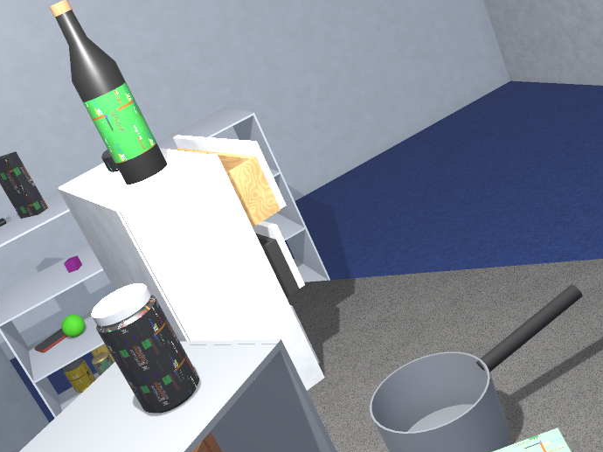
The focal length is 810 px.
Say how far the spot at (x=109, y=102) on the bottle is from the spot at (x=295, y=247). 144.8cm
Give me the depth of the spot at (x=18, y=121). 395.3cm
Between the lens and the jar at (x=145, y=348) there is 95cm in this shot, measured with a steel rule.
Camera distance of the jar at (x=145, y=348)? 95cm
